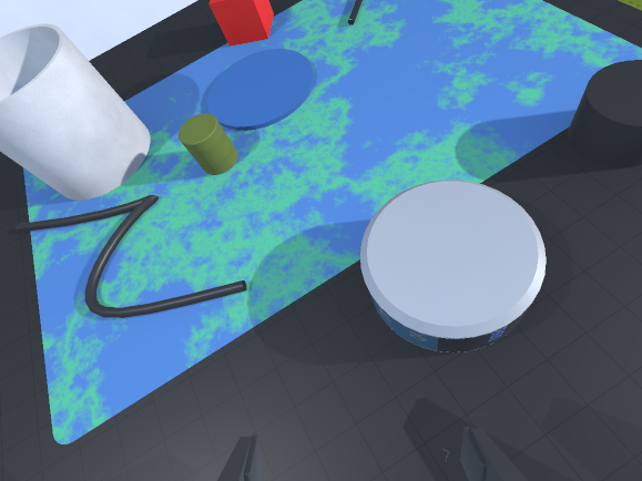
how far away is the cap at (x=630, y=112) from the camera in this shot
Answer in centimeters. Around 18.9cm.
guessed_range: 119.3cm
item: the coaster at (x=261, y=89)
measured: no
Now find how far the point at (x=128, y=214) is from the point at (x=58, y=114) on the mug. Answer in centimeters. 7.7cm or so.
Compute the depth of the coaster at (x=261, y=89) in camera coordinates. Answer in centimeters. It's about 32cm away.
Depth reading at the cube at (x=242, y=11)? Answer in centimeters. Depth: 34.1cm.
